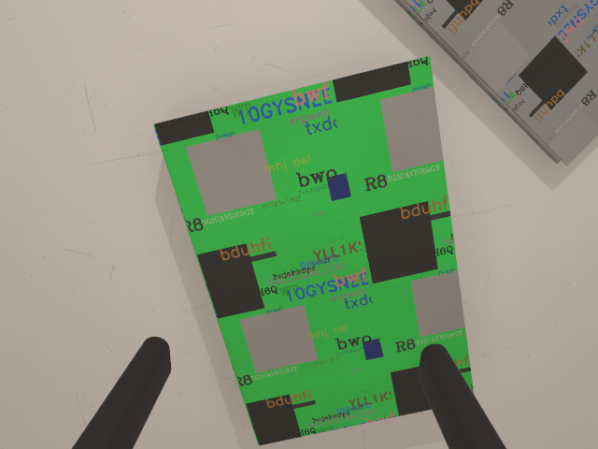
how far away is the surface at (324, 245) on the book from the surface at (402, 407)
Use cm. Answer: 11.8
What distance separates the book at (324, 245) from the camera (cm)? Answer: 21.2
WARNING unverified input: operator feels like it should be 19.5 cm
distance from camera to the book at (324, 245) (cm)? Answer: 21.2
